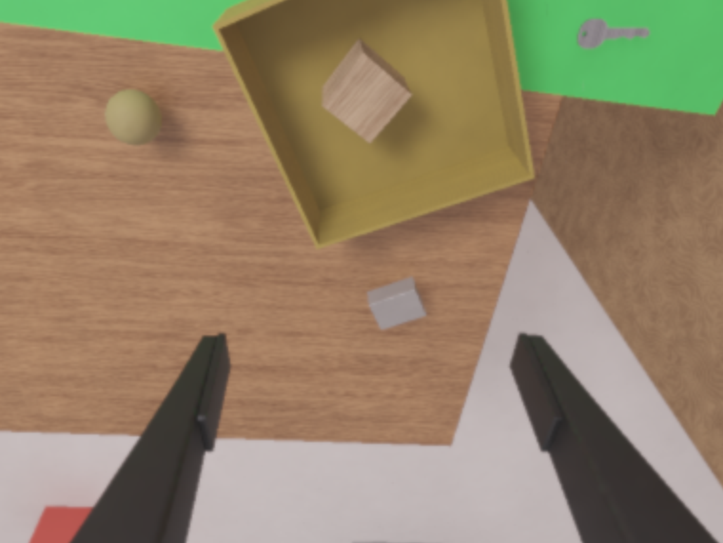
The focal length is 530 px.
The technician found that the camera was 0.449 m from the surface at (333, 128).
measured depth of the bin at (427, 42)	0.415 m
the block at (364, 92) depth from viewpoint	0.387 m
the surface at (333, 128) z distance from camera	0.449 m
